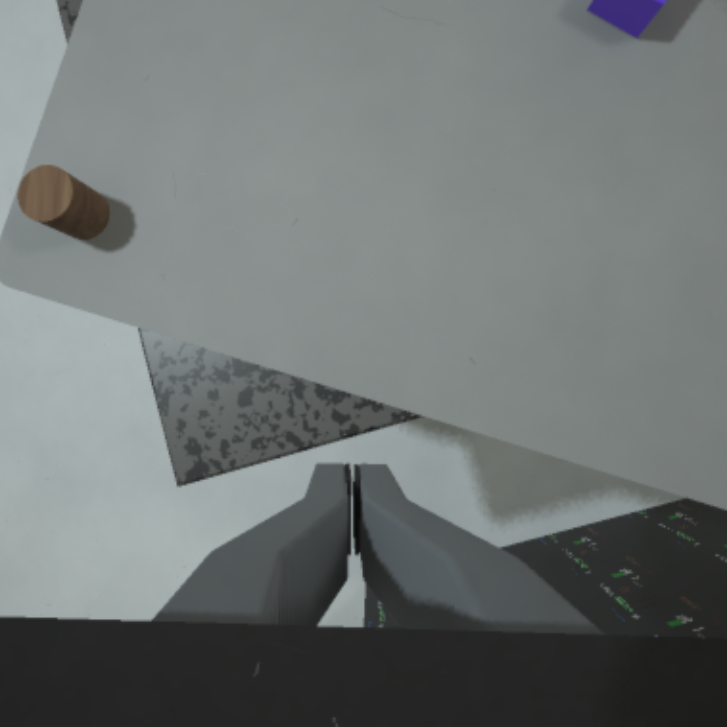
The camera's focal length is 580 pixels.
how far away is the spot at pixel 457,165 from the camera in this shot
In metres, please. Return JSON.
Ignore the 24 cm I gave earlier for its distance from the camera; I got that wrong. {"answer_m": 0.309}
